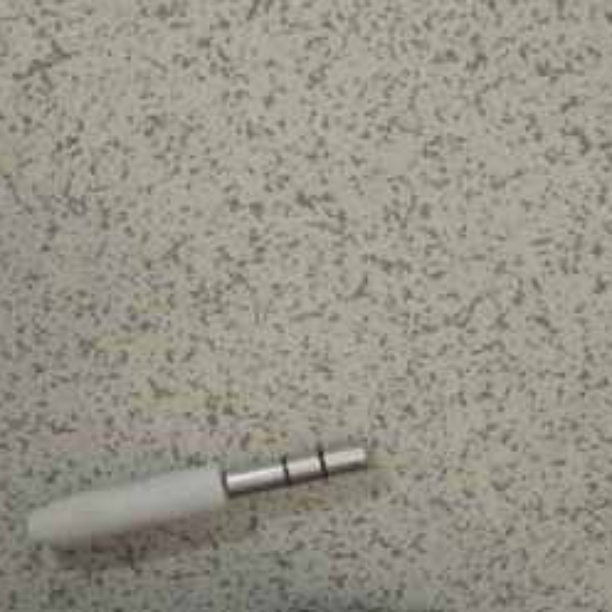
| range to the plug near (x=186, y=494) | 7.5 inches |
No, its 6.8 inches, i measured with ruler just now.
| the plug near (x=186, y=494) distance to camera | 6.8 inches |
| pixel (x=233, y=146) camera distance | 6.9 inches |
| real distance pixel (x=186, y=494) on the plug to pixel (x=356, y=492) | 1.3 inches |
